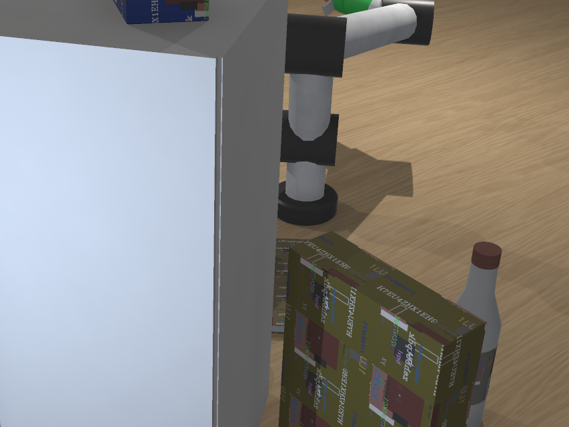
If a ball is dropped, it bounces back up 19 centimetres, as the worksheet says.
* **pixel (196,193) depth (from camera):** 61 centimetres.
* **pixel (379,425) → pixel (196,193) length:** 32 centimetres.
